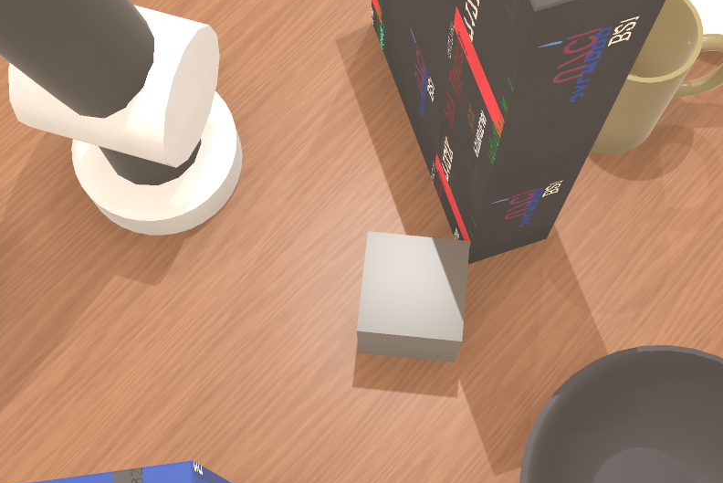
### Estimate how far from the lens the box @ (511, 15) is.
36.5 cm

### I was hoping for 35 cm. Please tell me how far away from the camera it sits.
36.5 cm

